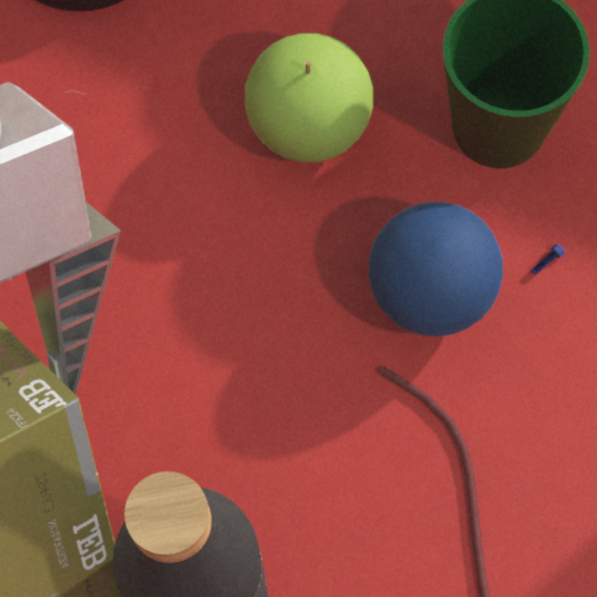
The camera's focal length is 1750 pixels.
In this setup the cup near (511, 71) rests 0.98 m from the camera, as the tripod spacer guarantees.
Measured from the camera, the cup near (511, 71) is 0.98 m away.
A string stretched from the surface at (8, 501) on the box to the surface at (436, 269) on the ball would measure 0.25 m.
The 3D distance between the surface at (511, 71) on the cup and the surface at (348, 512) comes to 0.26 m.
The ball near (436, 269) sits 0.89 m from the camera.
